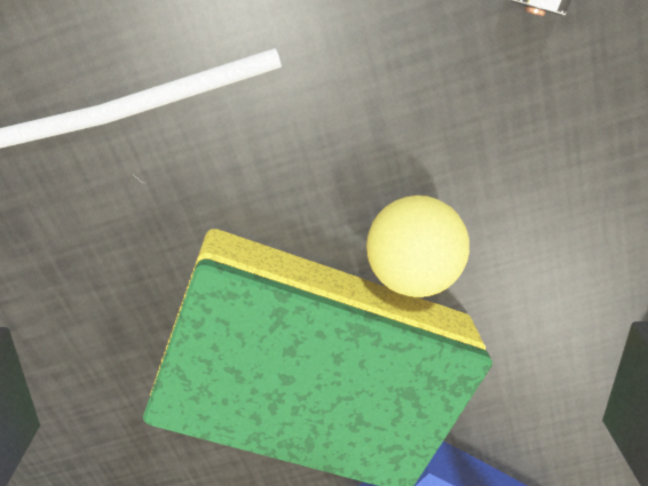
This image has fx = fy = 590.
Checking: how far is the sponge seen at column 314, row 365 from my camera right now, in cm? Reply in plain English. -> About 16.7 centimetres.
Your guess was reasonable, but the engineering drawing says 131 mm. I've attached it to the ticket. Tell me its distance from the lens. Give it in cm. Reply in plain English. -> I'll go with the given 13.1 centimetres.
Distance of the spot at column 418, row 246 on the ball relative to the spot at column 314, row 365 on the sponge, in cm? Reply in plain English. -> I get 3.6 centimetres.
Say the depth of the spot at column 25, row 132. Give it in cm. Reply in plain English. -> Depth: 12.2 centimetres.
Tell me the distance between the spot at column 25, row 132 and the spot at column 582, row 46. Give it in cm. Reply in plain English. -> Straight line: 11.7 centimetres.
